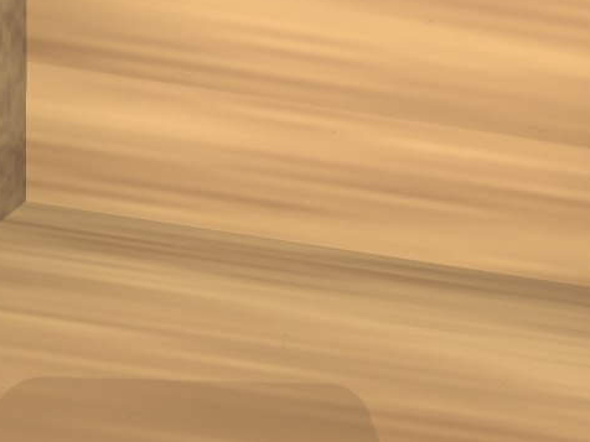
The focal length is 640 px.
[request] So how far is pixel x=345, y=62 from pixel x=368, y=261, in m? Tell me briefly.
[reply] approx 0.041 m
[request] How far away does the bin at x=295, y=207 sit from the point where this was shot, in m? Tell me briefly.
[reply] The camera is 0.134 m from the bin at x=295, y=207.
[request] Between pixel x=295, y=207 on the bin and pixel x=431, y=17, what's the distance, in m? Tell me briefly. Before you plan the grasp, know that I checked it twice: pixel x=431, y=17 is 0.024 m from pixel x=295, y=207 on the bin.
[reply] The answer is 0.024 m.
